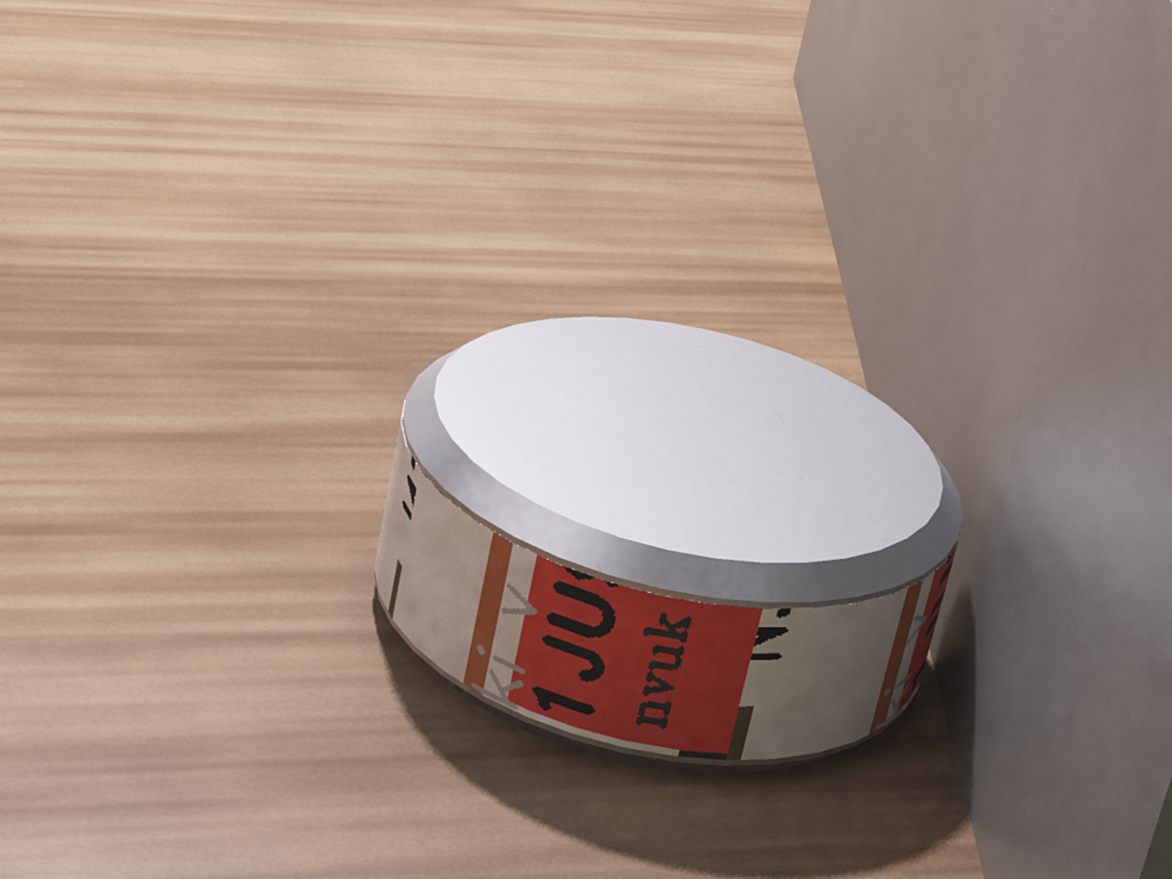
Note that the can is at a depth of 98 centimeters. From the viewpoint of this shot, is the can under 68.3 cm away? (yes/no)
no
